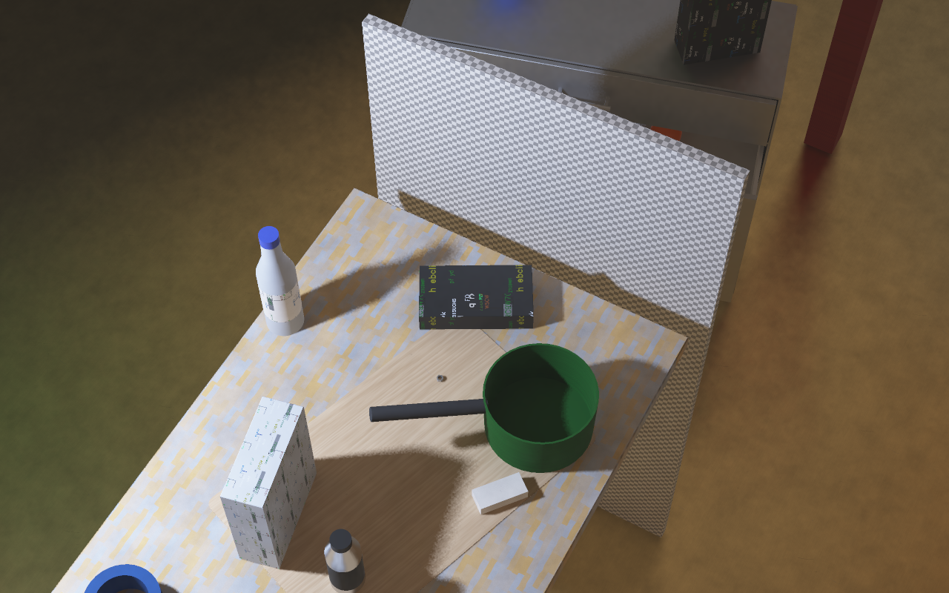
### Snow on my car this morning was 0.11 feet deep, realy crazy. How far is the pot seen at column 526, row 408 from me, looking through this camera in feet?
7.7 feet.

